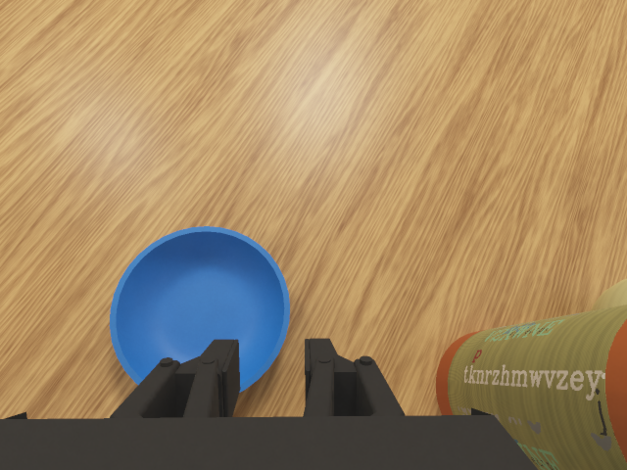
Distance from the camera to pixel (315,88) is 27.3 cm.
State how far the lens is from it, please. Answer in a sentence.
The camera is separated from pixel (315,88) by 27.3 cm.
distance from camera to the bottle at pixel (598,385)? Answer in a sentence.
The bottle at pixel (598,385) has a depth from the camera of 11.3 cm.
